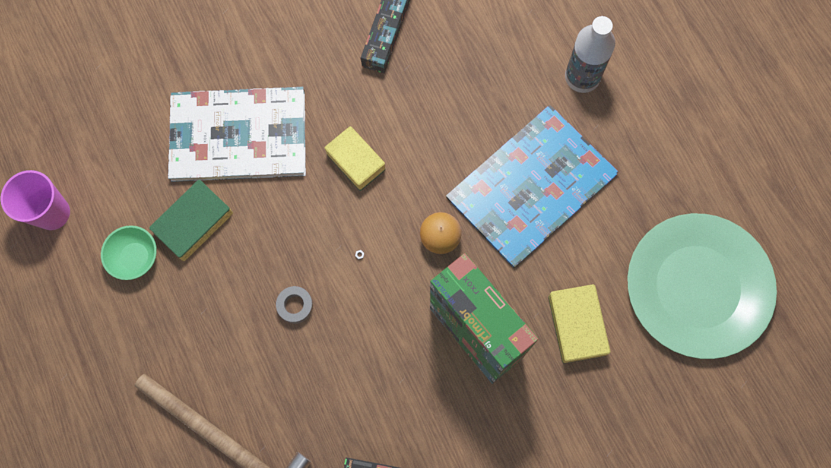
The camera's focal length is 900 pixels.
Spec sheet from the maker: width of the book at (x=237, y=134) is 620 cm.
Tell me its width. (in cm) That 620 cm doesn't fit this picture. I'd estimate 16 cm.
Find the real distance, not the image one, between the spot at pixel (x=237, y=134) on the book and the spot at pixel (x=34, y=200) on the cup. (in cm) 35 cm
